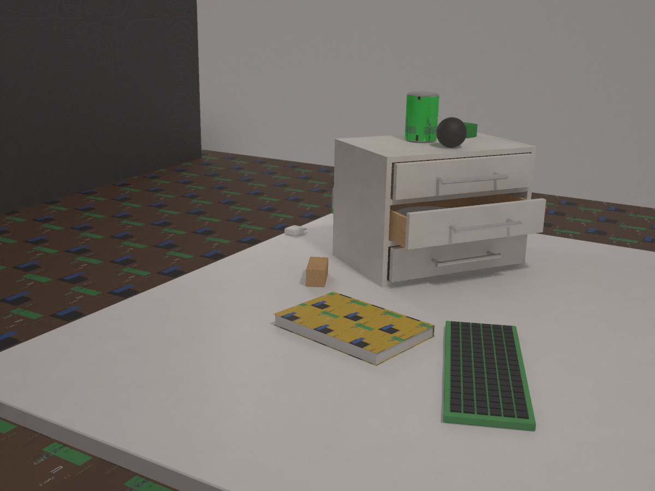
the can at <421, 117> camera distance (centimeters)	171.7
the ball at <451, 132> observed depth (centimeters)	164.4
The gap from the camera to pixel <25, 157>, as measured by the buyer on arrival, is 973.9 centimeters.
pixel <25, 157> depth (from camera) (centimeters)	973.9
